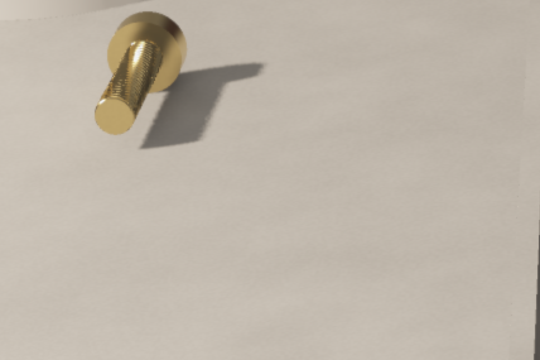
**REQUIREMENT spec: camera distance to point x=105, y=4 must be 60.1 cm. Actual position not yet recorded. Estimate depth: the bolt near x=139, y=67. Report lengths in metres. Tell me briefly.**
That's 0.66 metres.

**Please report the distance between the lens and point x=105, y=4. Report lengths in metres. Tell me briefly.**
It's 0.731 metres away.

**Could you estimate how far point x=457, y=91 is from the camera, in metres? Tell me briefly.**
Point x=457, y=91 sits about 0.652 metres away.

